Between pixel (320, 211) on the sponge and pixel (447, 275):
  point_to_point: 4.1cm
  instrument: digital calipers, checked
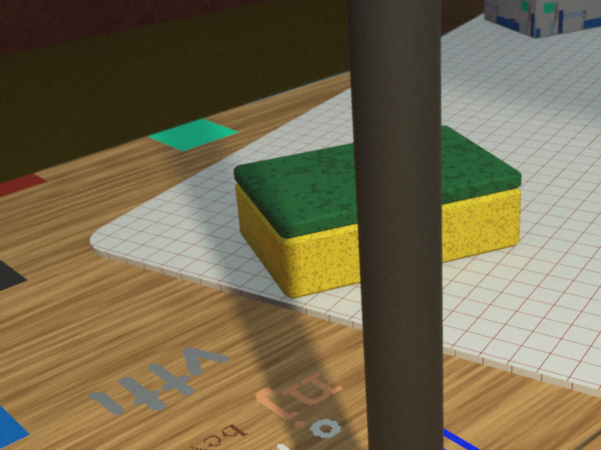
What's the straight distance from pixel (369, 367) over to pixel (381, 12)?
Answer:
5cm
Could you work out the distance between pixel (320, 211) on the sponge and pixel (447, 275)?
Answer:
4.1cm
